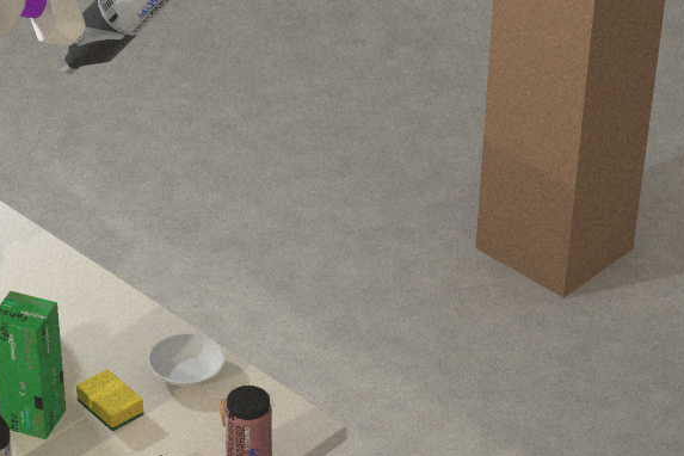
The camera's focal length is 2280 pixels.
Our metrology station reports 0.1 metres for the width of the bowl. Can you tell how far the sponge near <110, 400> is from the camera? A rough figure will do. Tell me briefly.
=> The camera sees the sponge near <110, 400> at a depth of 3 metres.
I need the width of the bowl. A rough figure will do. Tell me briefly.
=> The width of the bowl is 0.1 metres.
